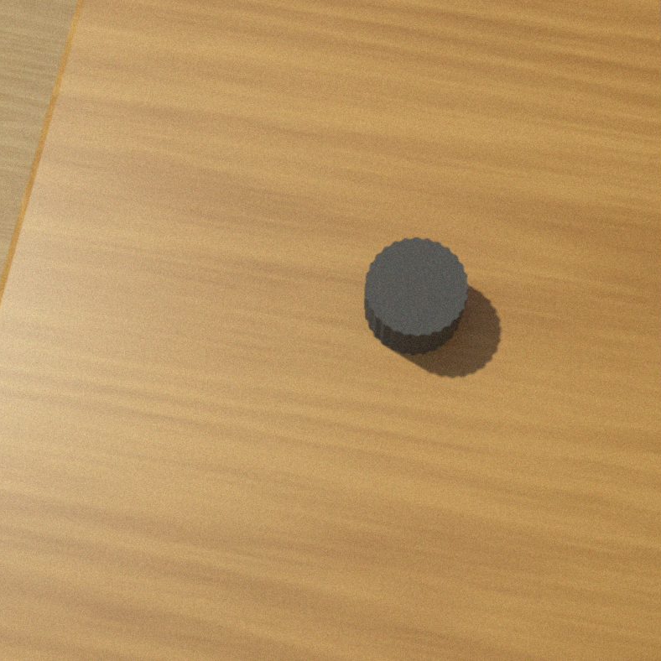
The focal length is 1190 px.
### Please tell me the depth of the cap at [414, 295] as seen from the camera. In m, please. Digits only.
0.199

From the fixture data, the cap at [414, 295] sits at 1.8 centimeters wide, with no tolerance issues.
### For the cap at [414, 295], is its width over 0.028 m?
No.

